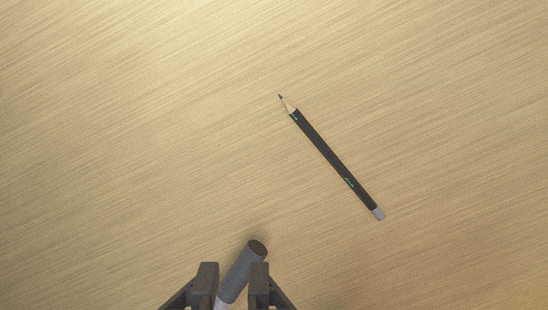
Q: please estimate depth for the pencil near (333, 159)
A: 21.5 cm
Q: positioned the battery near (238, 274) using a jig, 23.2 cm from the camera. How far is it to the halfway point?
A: 11.6 cm
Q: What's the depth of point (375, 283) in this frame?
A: 26 cm
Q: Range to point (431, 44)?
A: 19.8 cm
